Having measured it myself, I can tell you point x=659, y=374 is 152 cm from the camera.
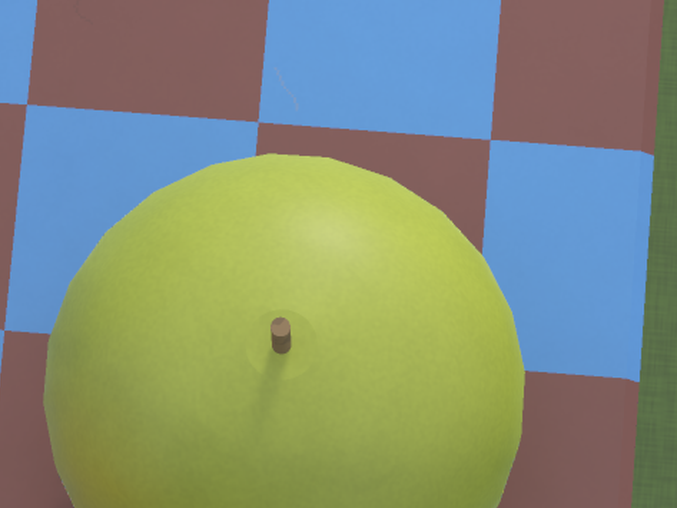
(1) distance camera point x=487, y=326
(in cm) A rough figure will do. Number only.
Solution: 58
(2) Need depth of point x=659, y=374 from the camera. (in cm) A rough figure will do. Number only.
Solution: 152
